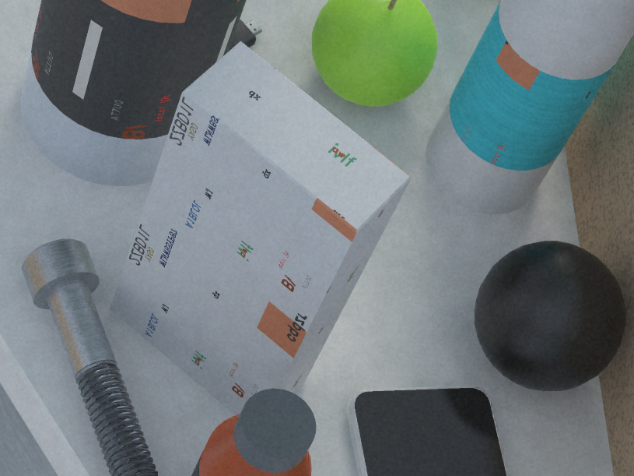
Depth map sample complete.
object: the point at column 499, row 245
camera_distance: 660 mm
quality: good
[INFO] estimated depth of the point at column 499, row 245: 660 mm.
